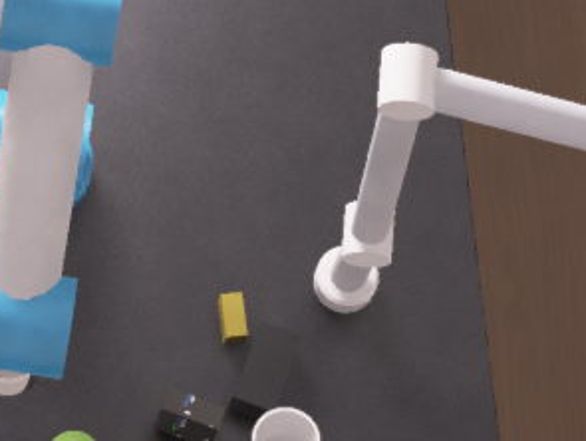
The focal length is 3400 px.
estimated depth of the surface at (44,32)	3.39 metres.
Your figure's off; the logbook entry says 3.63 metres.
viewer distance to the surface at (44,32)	3.63 metres.
